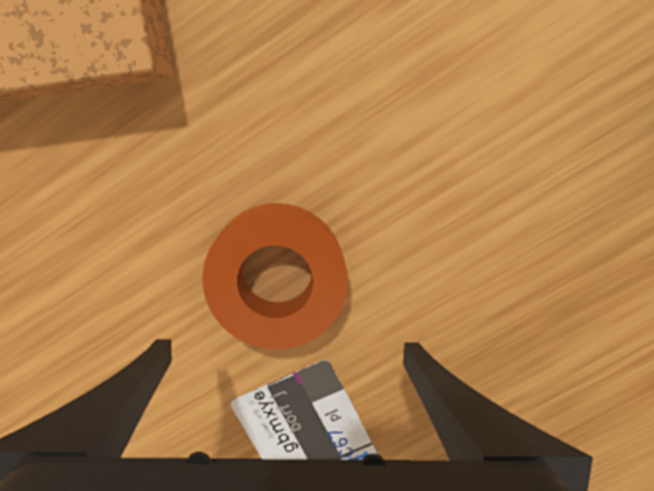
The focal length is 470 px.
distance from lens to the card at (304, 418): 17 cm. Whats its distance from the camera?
17 cm from the camera.

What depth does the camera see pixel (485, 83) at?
14.6 cm.

